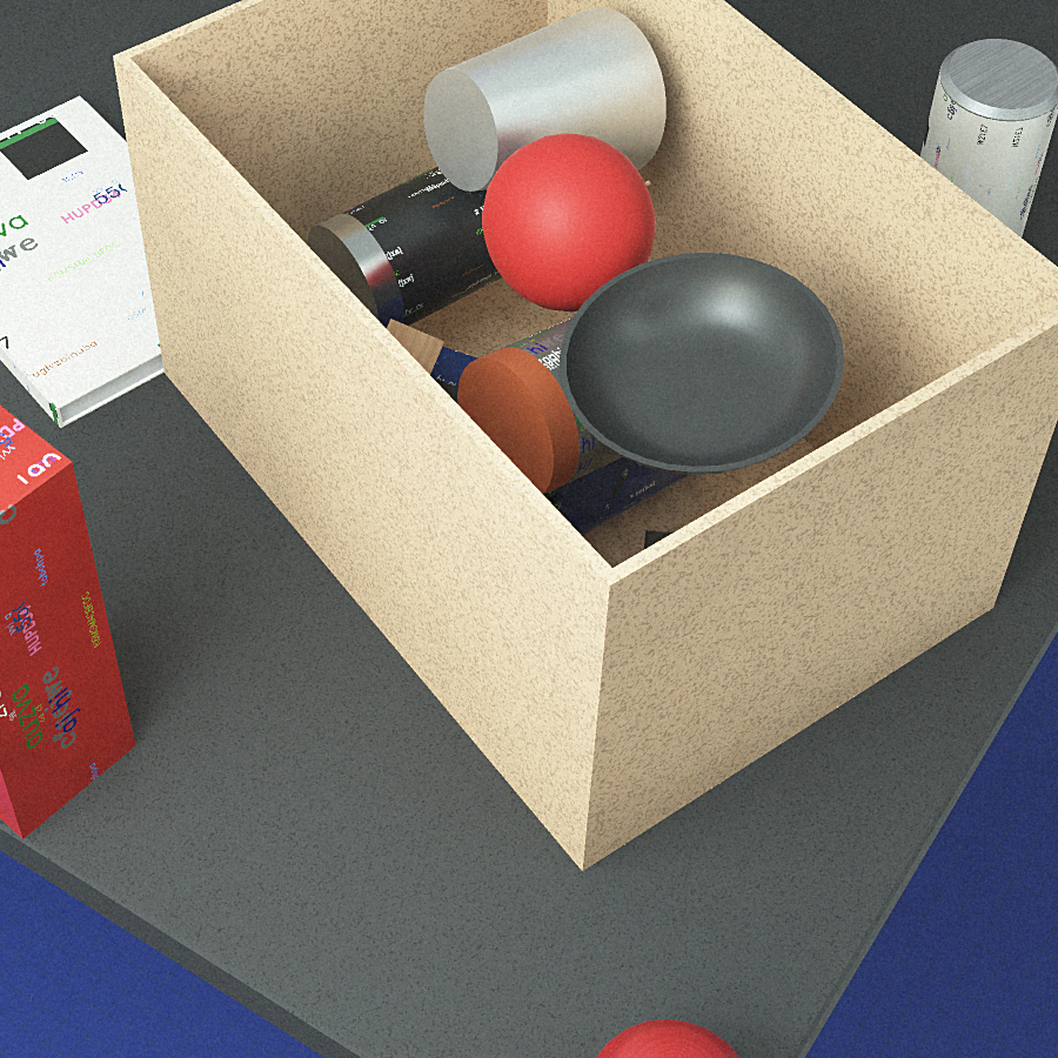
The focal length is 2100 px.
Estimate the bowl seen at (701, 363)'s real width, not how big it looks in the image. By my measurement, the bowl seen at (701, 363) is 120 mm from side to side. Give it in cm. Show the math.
Physical size ~ 12.0 cm (given)
So the width is 12.0 cm.
